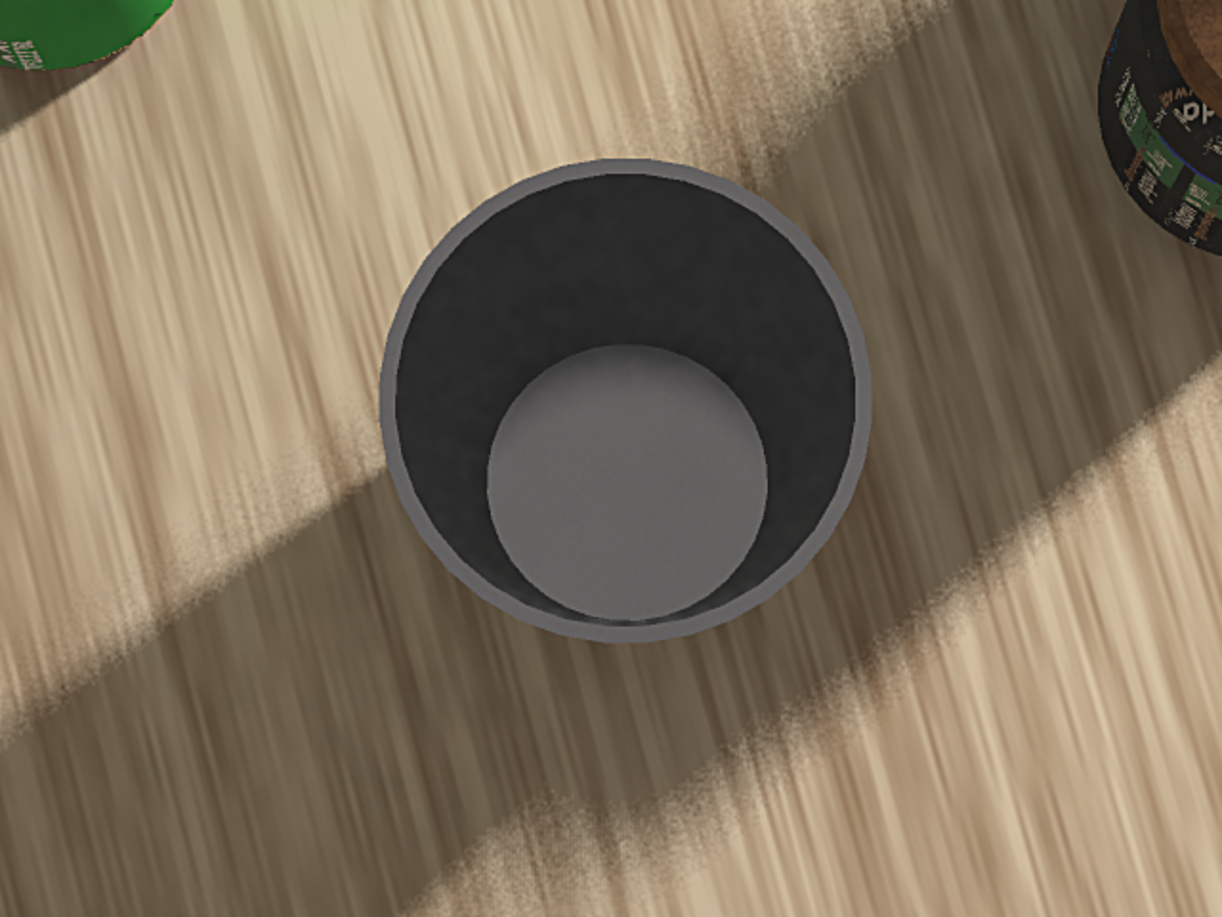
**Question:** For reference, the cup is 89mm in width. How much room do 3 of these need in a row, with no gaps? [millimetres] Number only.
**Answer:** 267

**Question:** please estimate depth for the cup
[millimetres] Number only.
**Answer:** 864

